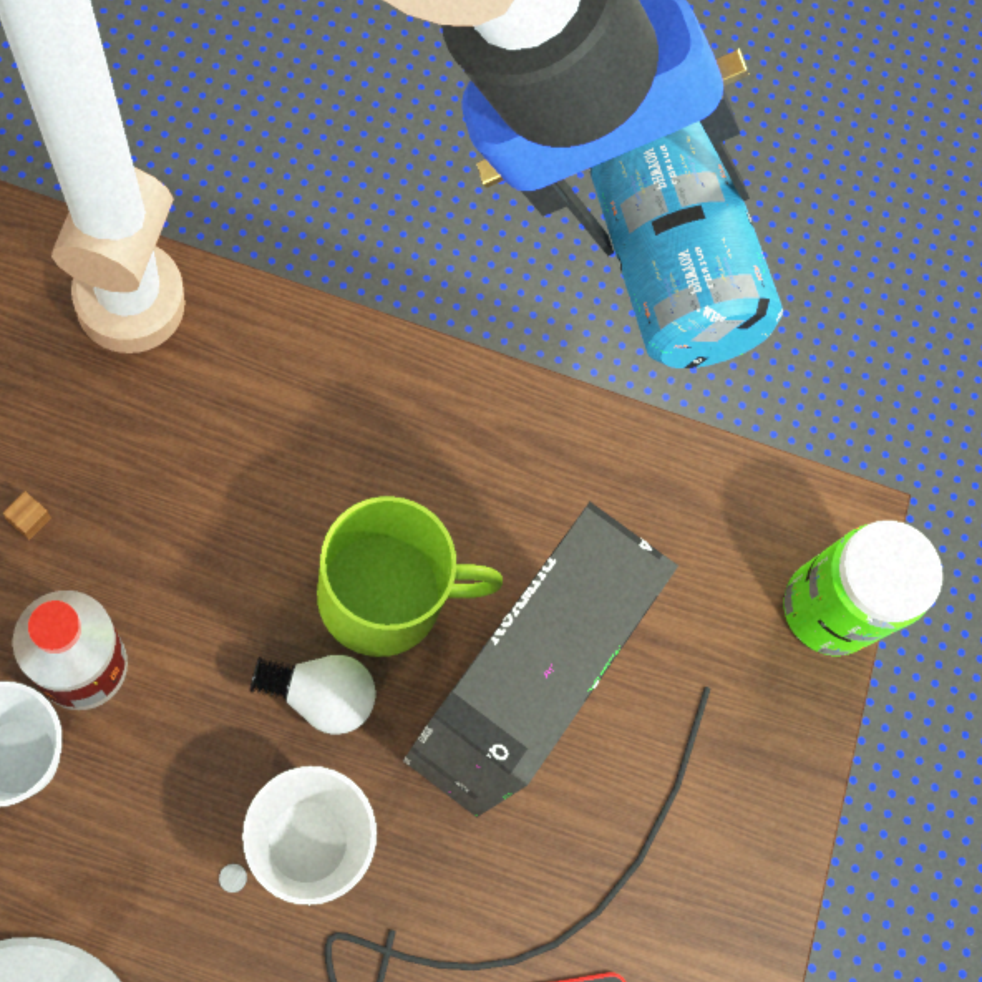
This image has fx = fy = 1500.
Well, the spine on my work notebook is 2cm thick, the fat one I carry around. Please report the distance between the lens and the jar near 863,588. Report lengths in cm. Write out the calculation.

Actual size ~ 6.8 cm
Endpoints: (838, 541), (885, 634)
Apparent size = sqrt((885 - 838)**2 + (634 - 541)**2) = 104 px
Distance = focal length * actual size / apparent size = 1500 * 6.8 / 104 = 98.1 cm
